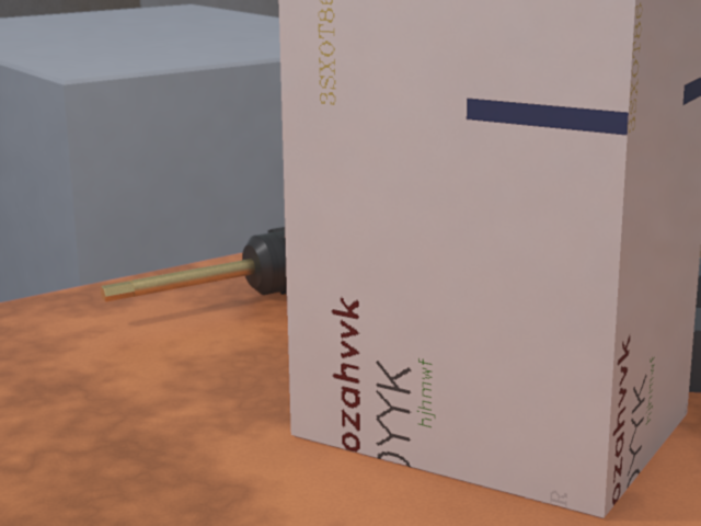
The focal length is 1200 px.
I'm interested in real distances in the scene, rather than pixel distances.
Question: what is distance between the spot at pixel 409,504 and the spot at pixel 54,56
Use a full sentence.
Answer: As the crow flies, the spot at pixel 409,504 to the spot at pixel 54,56 is 124.5 centimeters.

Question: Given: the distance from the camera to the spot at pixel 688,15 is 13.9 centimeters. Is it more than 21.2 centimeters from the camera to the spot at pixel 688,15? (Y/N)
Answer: N

